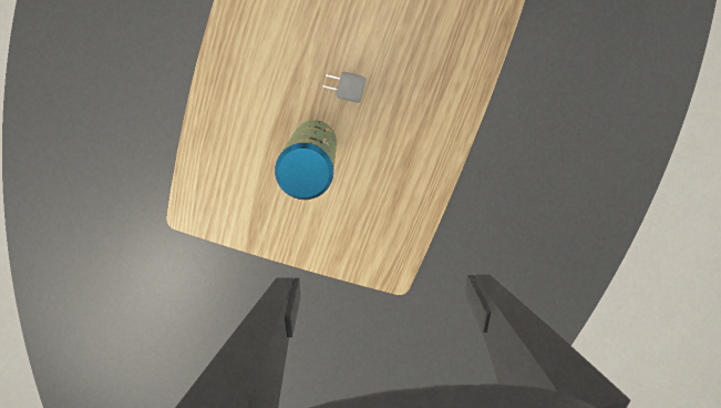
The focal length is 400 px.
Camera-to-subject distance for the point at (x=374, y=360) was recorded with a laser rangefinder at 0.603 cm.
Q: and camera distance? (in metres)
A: 0.603 cm can't be right. It looks like about 0.603 metres.
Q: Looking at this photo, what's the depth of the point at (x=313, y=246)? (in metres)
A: That's 0.524 metres.
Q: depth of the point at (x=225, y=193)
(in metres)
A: 0.493 metres, roughly.
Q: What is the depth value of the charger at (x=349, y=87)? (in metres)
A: It's about 0.427 metres away.
